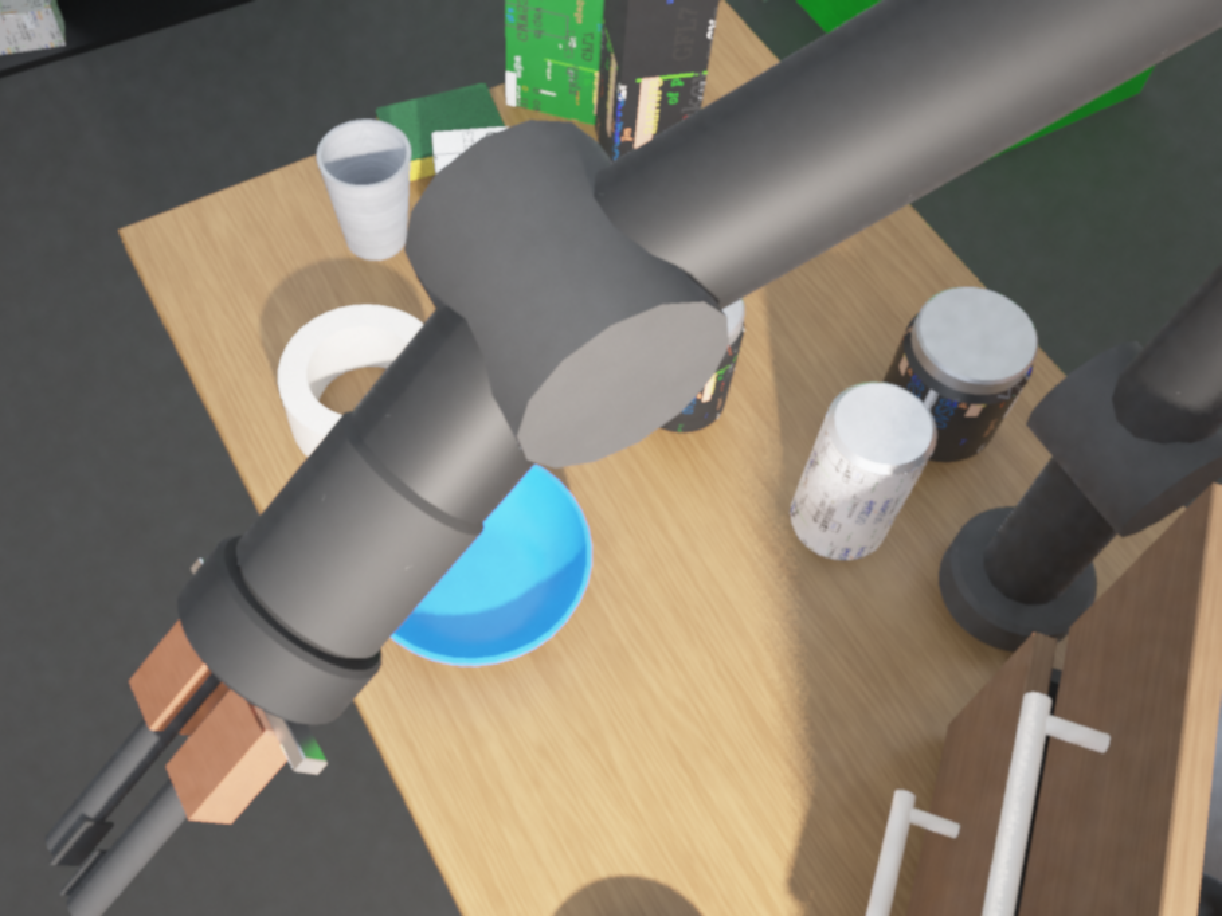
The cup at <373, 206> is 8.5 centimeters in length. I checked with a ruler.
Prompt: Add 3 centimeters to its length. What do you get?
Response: It works out to 11.5 centimeters.

